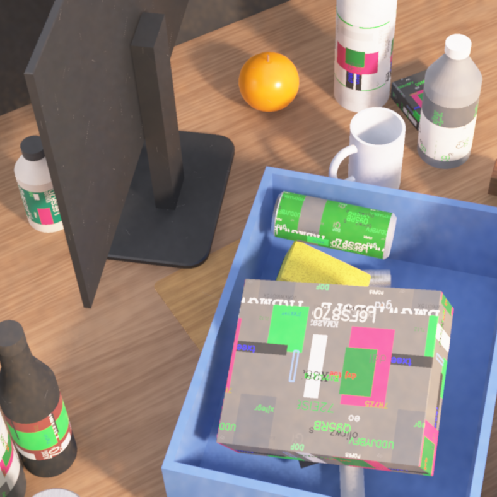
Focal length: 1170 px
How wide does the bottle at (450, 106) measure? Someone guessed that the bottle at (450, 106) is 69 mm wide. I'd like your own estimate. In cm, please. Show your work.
Distance from the camera ≈ 144.0 cm
Endpoints: (423, 97), (478, 105)
Size in the image = √((478 - 423)² + (105 - 97)²) = 56 px
Physical size = distance from the camera × size in the image / focal length = 144.0 × 56 / 1170 = 6.9 cm
